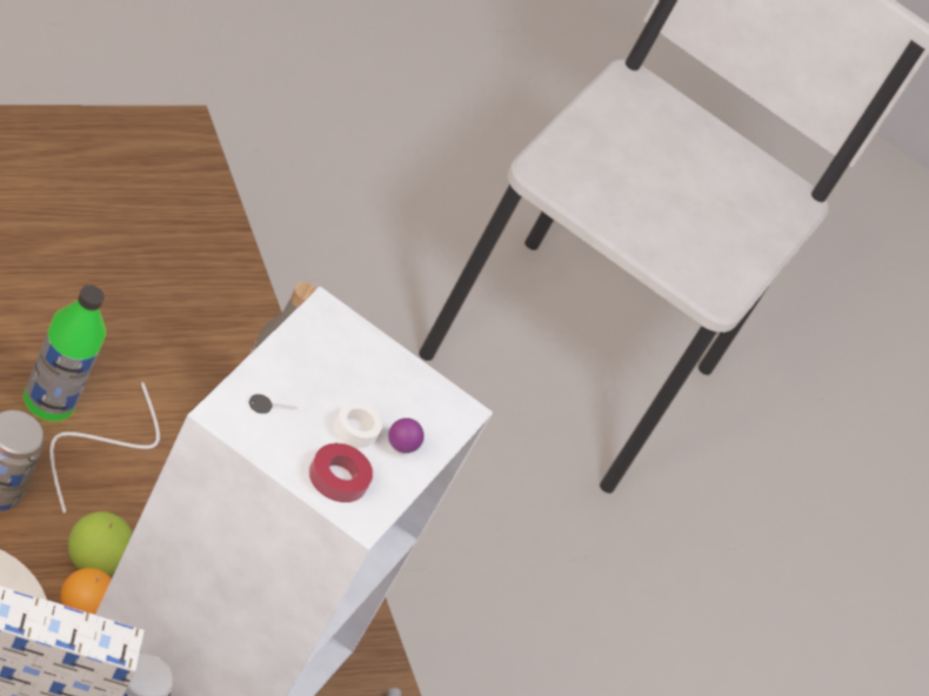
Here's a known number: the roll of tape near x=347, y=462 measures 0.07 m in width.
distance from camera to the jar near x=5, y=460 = 3.8 m.
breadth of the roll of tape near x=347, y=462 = 0.07 m.
